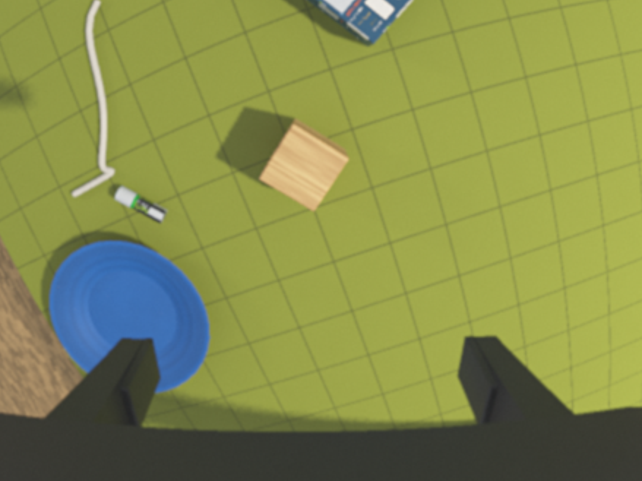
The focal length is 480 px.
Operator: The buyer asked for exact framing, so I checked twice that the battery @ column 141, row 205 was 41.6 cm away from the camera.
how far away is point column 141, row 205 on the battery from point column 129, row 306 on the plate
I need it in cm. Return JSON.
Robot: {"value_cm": 11.5}
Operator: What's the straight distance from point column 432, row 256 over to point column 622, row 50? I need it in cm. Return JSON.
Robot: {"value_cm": 28.8}
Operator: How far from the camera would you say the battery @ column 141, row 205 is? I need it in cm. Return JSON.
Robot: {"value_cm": 41.6}
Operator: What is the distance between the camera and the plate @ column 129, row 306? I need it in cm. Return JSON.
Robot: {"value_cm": 46.2}
